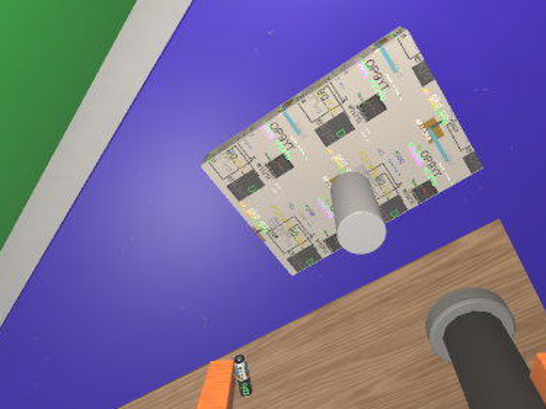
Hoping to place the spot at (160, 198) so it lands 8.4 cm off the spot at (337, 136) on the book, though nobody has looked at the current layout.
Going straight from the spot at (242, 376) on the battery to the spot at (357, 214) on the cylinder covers 28.1 cm.
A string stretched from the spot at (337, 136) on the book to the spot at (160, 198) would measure 17.8 cm.
